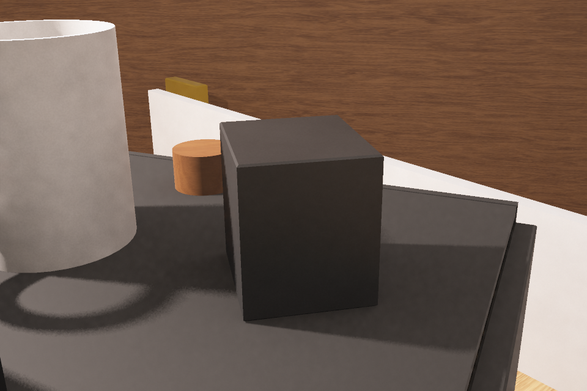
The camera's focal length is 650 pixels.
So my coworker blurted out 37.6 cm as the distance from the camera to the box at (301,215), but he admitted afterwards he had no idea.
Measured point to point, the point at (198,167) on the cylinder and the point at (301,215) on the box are 14.5 cm apart.
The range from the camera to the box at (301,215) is 23.6 cm.
